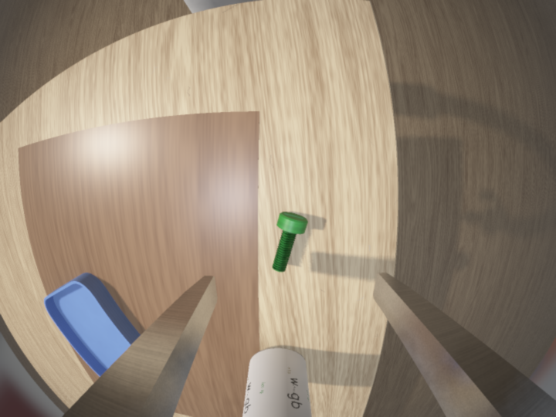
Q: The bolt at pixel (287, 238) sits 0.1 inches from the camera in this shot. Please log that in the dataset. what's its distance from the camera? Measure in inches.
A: Roughly 5.8 inches. The 0.1 inches figure must have the wrong number or unit.
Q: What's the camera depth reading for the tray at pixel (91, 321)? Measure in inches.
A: 7.3 inches
